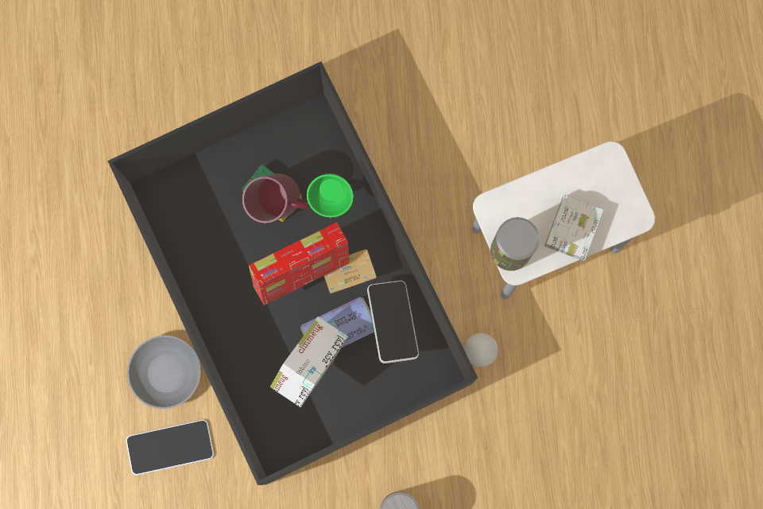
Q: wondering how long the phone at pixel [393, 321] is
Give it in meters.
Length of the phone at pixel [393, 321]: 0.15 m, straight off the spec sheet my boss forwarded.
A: 0.15 m
